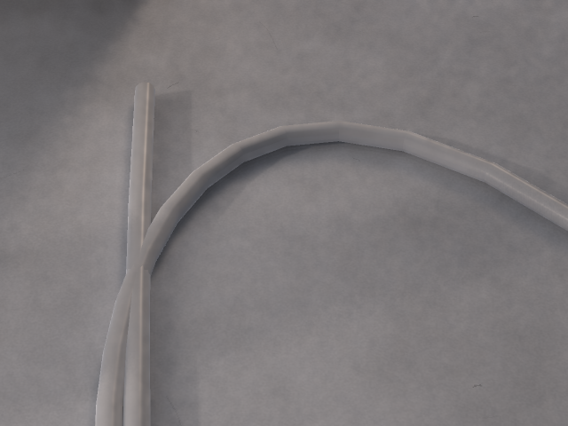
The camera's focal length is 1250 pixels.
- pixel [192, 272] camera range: 0.347 m
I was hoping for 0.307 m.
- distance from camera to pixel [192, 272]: 0.347 m
